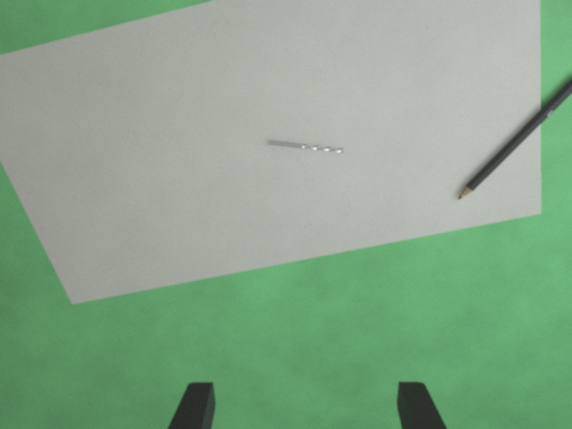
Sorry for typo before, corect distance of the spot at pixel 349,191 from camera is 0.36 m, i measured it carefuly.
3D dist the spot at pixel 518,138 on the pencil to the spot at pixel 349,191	0.127 m
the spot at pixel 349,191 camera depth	0.36 m
